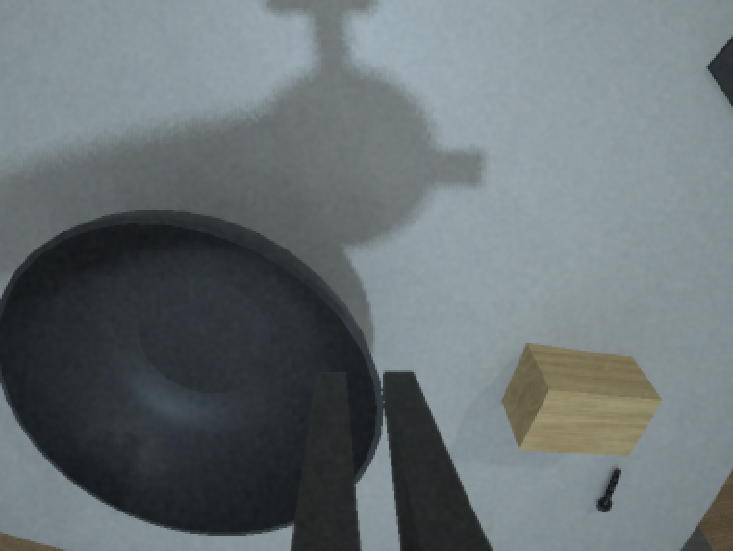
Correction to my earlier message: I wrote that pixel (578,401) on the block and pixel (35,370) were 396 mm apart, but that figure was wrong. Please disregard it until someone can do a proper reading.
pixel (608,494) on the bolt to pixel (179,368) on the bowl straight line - 306 mm
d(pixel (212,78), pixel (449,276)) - 151 mm
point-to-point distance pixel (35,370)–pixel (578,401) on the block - 282 mm
